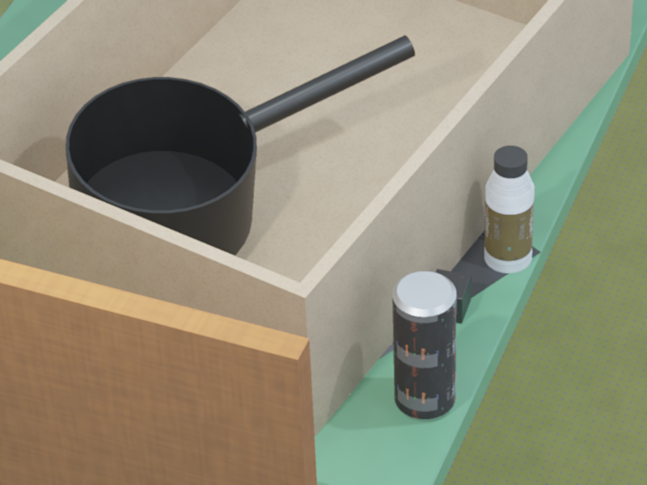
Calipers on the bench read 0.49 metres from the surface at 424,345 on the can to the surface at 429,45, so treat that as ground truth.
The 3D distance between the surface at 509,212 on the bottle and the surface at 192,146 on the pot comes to 0.29 metres.
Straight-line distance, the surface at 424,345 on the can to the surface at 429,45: 0.49 metres.
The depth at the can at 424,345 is 1.88 metres.
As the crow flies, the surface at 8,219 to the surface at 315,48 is 0.44 metres.
